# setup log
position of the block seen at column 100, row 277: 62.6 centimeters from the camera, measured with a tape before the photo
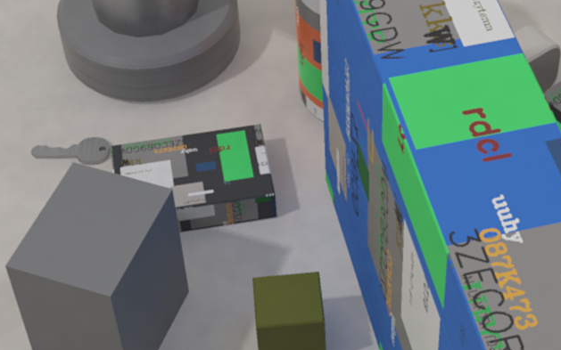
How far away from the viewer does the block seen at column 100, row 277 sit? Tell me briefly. 62.6 centimeters, going by the figure you gave.
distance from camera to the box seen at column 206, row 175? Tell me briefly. 74.7 centimeters.
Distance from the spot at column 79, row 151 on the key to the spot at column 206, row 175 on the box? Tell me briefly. 8.5 centimeters
